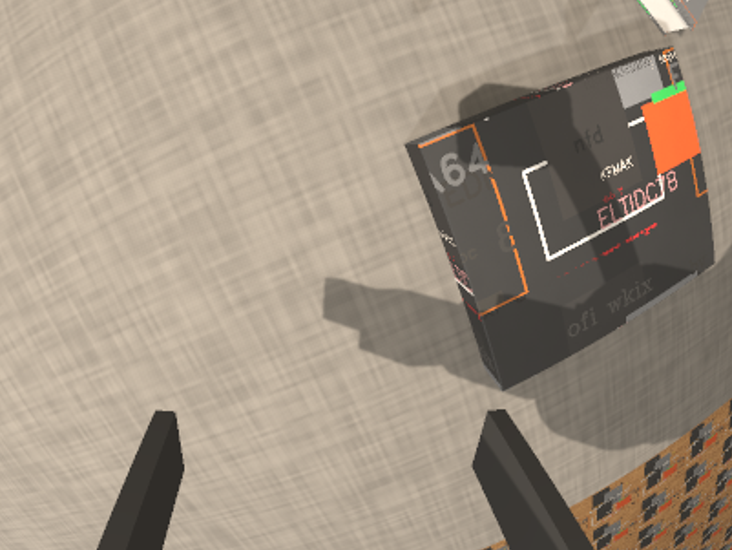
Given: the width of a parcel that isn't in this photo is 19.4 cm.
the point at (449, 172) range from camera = 18.8 cm
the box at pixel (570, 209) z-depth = 20.1 cm
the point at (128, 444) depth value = 23.5 cm
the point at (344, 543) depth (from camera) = 27.9 cm
